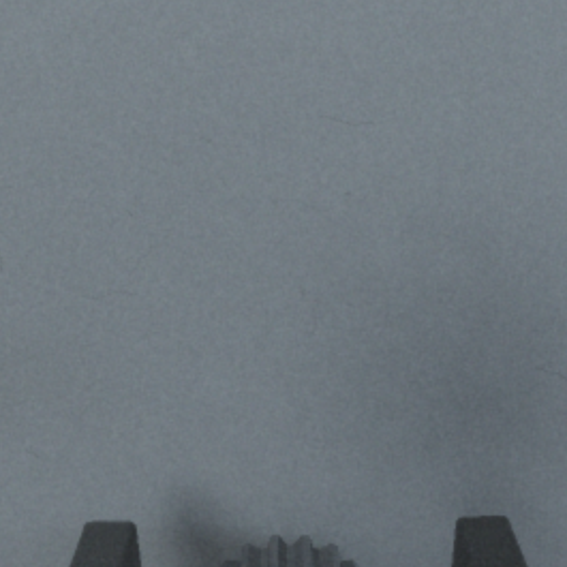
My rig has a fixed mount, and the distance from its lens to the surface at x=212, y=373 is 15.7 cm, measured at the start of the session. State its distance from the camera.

15.7 cm

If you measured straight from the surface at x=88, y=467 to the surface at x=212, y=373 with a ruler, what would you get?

about 3.5 cm

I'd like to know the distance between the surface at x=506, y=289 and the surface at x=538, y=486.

about 4.7 cm

